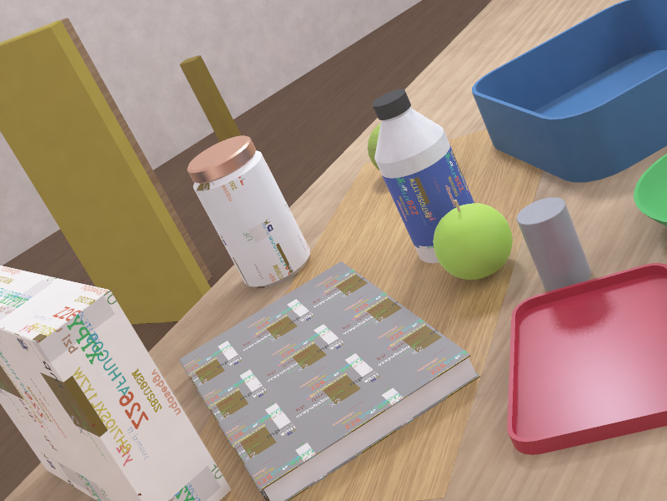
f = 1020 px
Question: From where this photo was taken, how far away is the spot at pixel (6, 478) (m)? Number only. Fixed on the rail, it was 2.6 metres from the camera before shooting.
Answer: 2.6

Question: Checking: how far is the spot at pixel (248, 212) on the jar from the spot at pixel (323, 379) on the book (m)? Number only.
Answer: 0.251

